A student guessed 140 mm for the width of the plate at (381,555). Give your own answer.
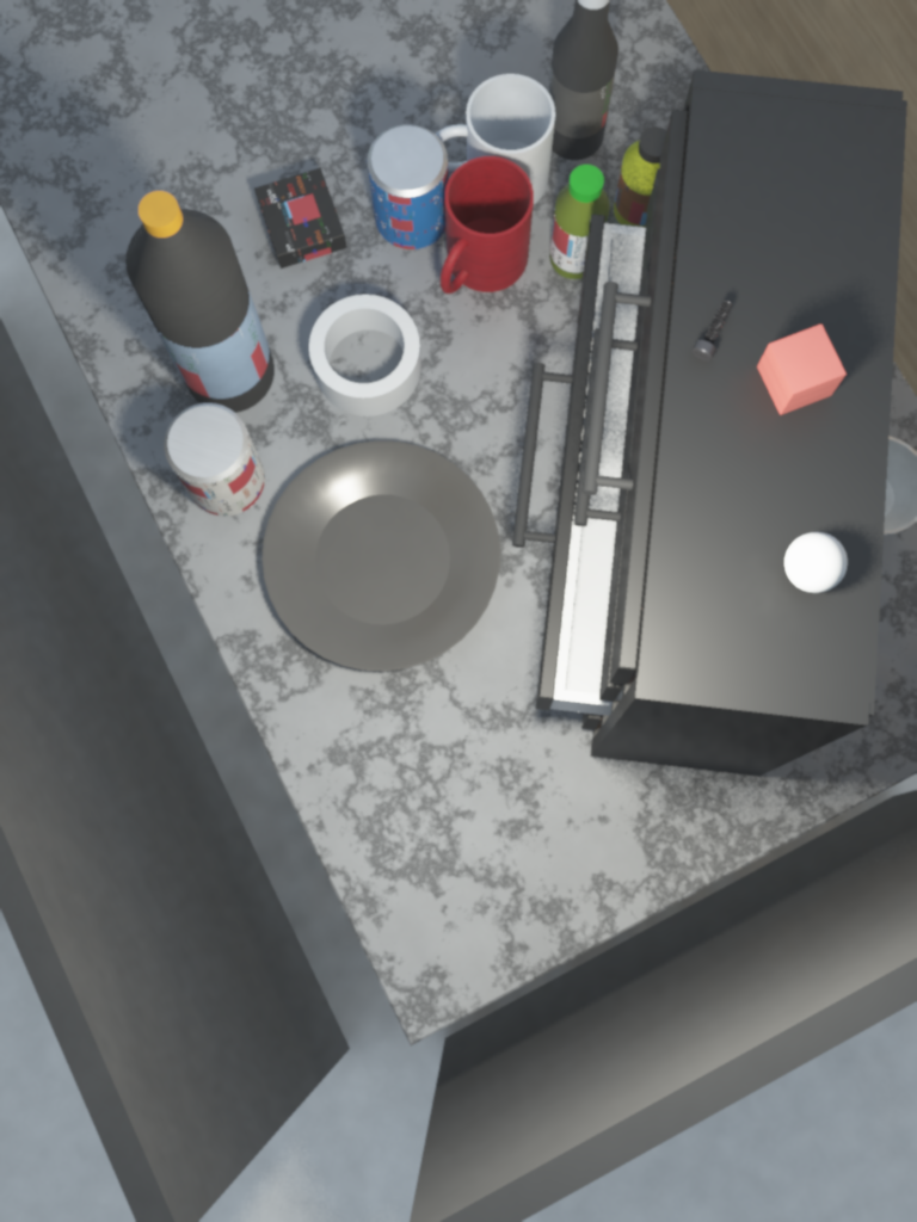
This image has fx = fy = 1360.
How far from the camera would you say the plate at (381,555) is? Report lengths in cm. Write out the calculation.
Actual span: about 21.9 cm
Edges: (263, 555), (499, 555)
Span in pixels = 499 - 263 = 236 px
Depth = focal length * actual span / span in pixels = 1360 * 21.9 / 236 = 126.2 cm
